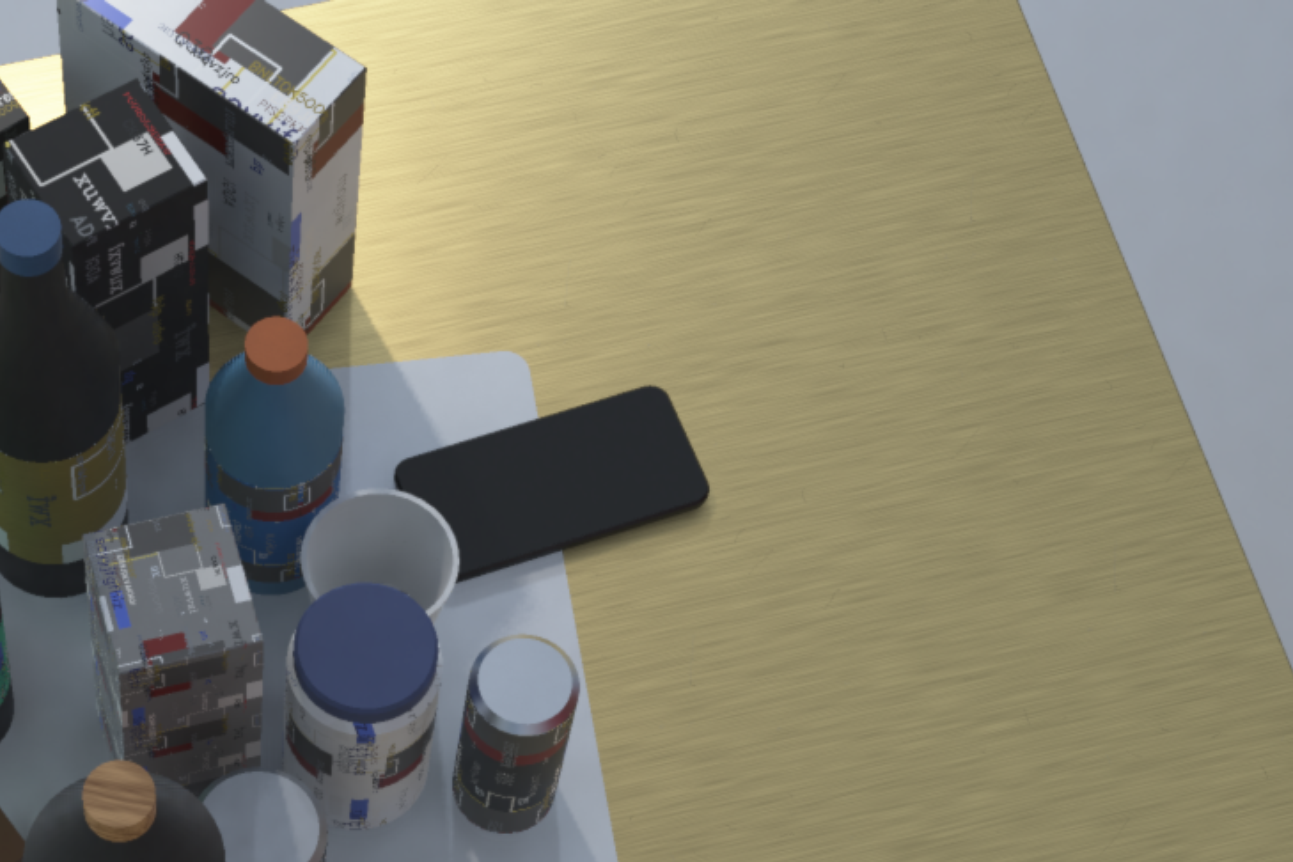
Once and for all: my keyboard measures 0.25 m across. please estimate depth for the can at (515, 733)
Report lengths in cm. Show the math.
Actual size: about 5.1 cm
Edges: (461, 723), (566, 744)
Apparent size = sqrt((566 - 461)^2 + (744 - 723)^2) = 107 px
Focal length: about 3320 px
Distance from the camera = focal length * actual size / apparent size = 3320 * 5.1 / 107 = 158.2 cm
